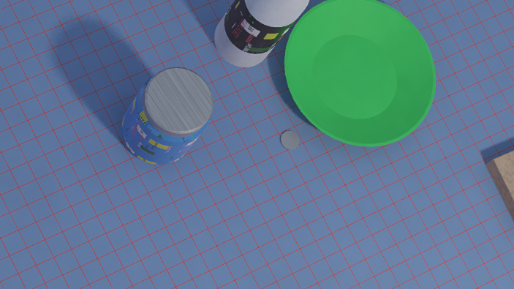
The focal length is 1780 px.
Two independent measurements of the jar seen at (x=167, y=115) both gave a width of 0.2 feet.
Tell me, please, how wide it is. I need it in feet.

According to the information above, 0.2 feet.

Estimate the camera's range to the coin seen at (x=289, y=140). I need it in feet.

The camera is 5.1 feet from the coin seen at (x=289, y=140).

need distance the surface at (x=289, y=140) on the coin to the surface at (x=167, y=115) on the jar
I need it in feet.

I get 0.5 feet.

